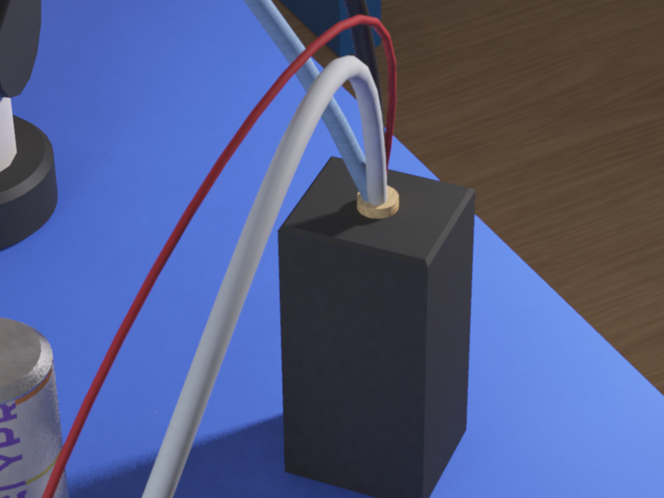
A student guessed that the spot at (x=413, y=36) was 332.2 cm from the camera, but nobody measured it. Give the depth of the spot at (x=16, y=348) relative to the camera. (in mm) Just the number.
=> 874
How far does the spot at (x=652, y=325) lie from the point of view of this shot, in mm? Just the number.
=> 2074
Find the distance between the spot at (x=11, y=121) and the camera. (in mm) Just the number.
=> 1140
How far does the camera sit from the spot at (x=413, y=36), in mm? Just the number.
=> 2480
